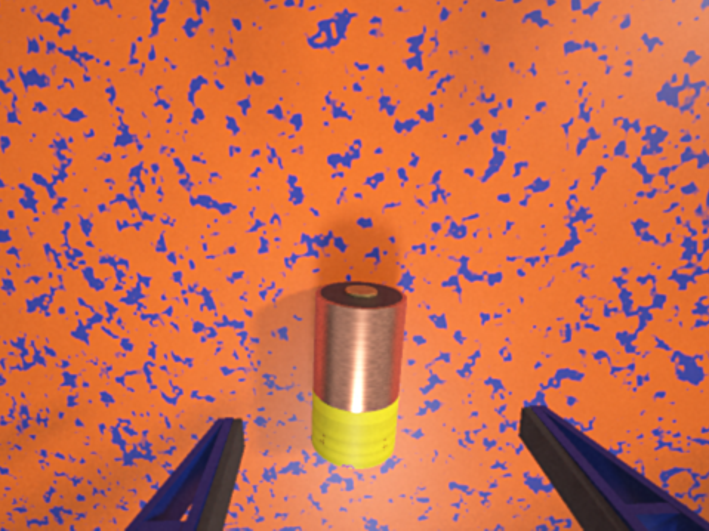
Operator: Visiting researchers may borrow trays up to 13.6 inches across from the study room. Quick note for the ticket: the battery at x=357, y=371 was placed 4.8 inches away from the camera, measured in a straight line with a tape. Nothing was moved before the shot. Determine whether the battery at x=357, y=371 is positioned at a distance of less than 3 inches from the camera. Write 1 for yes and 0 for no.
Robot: 0
